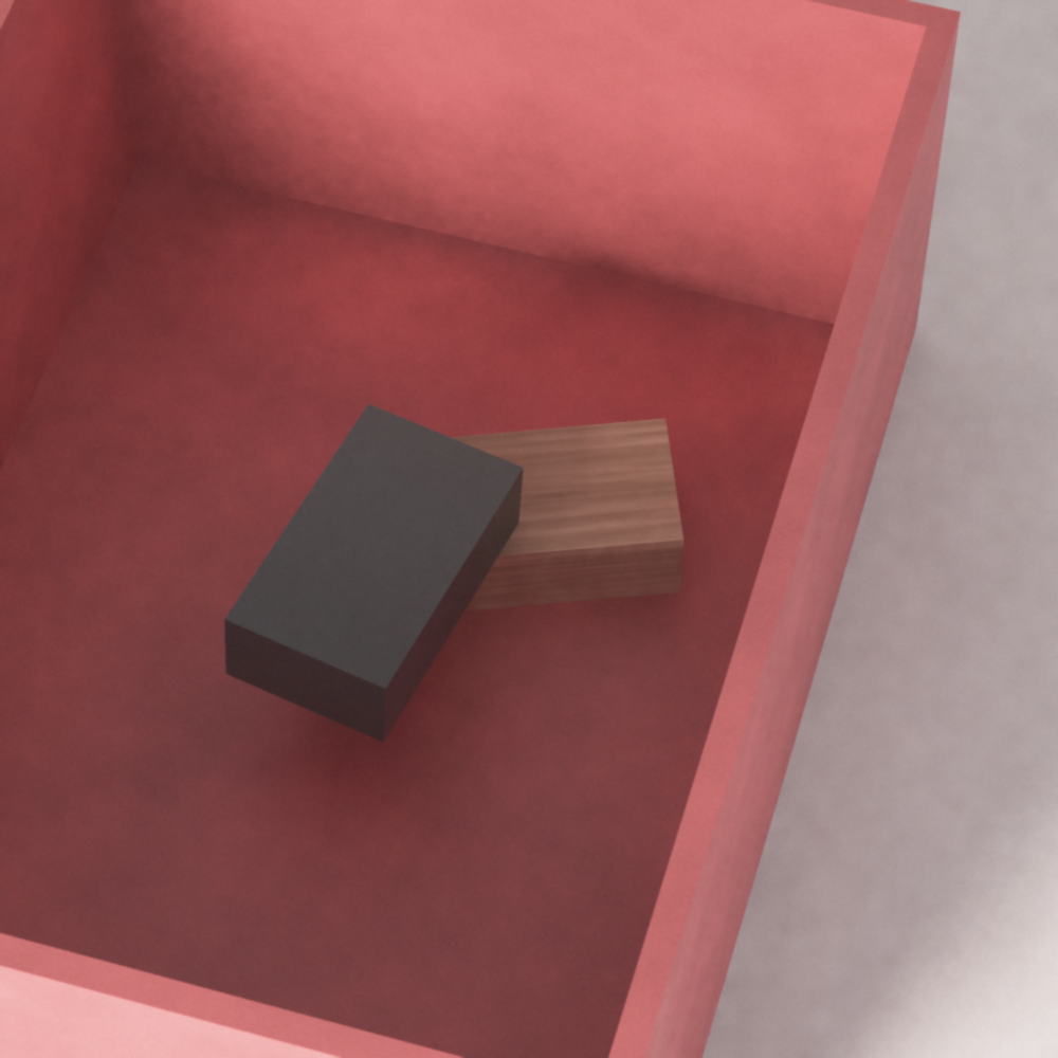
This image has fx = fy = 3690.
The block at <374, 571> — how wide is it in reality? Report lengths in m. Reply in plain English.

The block at <374, 571> has a width of 0.063 m.

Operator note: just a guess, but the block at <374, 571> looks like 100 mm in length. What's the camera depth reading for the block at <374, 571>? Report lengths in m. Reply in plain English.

The camera is separated from the block at <374, 571> by 1.177 m.

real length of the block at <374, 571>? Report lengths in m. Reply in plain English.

The true length of the block at <374, 571>, not its pixel size, is 0.103 m.

